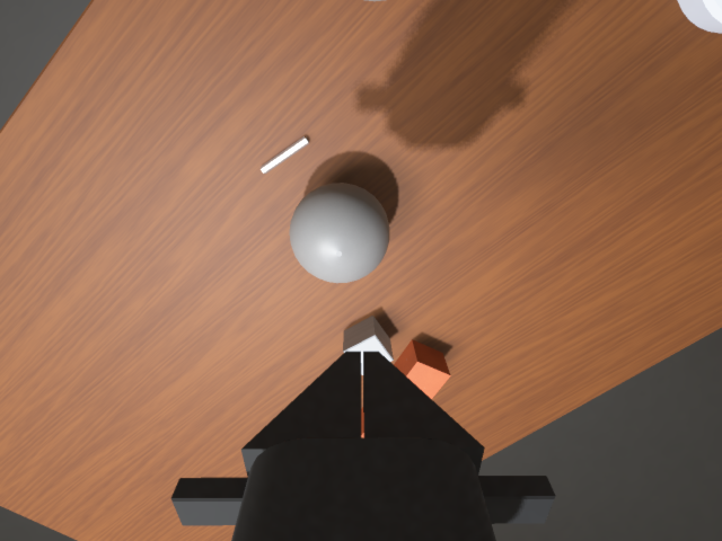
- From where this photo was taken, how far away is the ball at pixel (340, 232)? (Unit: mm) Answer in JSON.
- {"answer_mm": 224}
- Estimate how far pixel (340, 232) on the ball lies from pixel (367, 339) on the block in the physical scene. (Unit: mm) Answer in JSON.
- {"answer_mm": 111}
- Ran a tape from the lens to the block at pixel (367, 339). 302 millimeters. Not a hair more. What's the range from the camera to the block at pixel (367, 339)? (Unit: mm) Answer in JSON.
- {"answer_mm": 302}
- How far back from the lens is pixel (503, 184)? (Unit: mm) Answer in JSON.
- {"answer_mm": 280}
